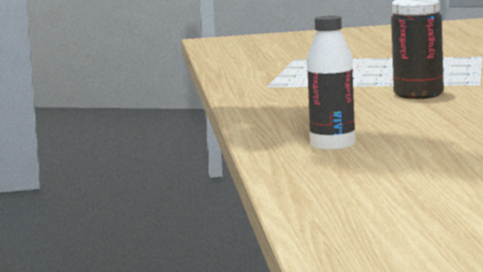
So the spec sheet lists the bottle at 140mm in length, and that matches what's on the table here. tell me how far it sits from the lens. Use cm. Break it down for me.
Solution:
True size = 14.0 cm (as stated)
Edge pixels: (327, 16), (333, 148)
Size in the image = √((333 - 327)² + (148 - 16)²) = 132 px
Focal length ≈ 1090 px
Depth = focal length · true size / size in the image = 1090 · 14.0 / 132 = 115.6 cm
